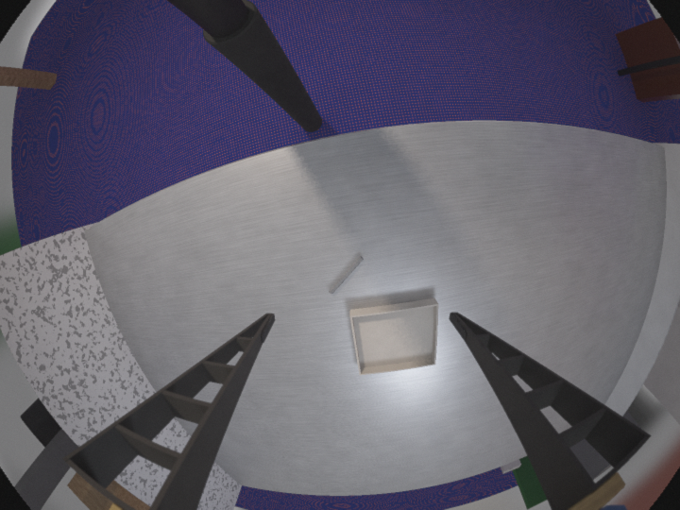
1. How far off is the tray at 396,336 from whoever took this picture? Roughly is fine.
14 inches.
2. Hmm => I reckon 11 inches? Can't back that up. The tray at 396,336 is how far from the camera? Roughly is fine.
14 inches.
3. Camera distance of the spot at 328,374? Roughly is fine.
16 inches.
